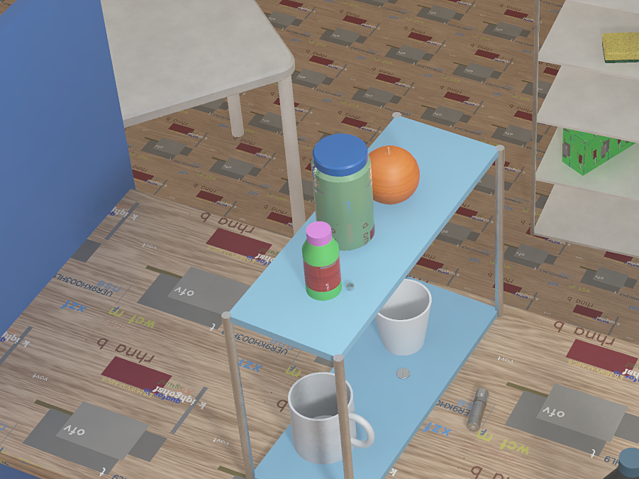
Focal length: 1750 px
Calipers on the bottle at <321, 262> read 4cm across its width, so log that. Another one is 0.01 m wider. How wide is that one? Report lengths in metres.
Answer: 0.05 m.
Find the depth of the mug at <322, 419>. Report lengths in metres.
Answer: Approximately 2.11 m.
